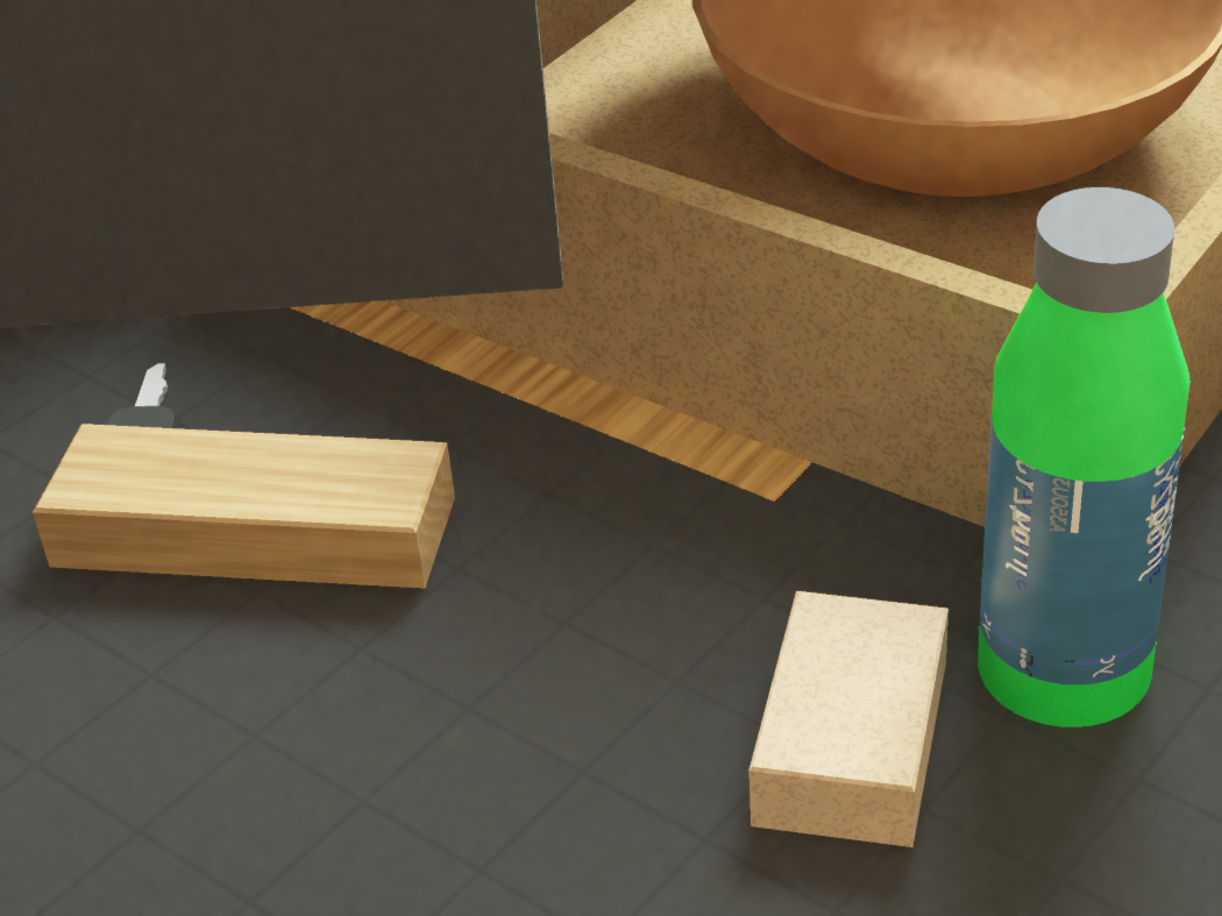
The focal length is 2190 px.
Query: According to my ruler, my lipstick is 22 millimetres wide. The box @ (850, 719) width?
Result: 41 millimetres.
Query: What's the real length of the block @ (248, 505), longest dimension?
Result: 108 millimetres.
